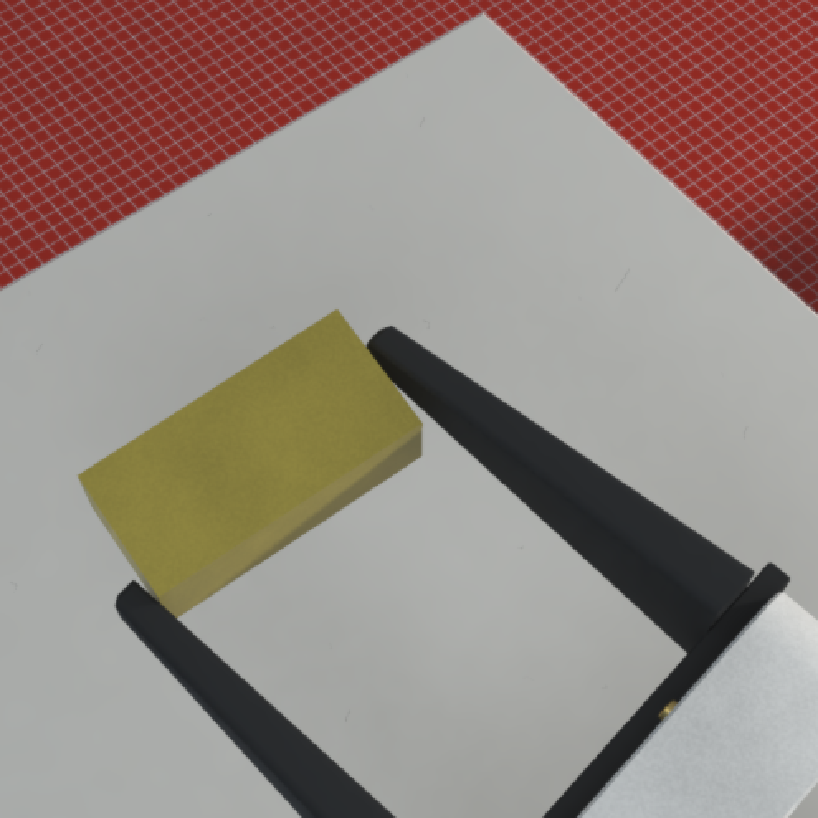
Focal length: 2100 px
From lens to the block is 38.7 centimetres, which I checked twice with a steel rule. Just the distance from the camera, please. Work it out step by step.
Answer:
Depth = 38.7 cm (given)
Answer: 38.7 cm
